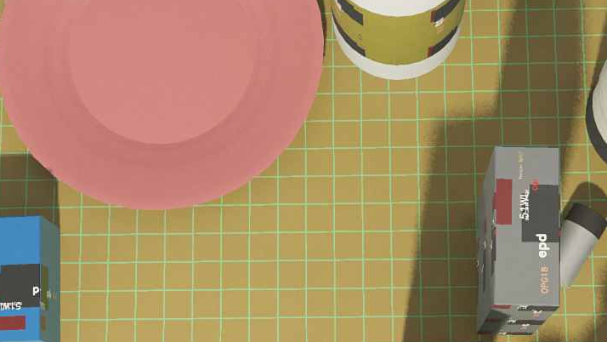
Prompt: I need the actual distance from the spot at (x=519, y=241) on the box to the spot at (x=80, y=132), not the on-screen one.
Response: 34 cm

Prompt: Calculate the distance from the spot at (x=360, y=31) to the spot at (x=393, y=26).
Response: 4 cm

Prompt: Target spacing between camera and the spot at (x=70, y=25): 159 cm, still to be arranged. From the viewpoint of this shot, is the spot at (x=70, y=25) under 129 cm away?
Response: yes

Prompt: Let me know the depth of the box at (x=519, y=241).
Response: 88 cm

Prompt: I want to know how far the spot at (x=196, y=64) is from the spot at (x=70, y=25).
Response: 9 cm

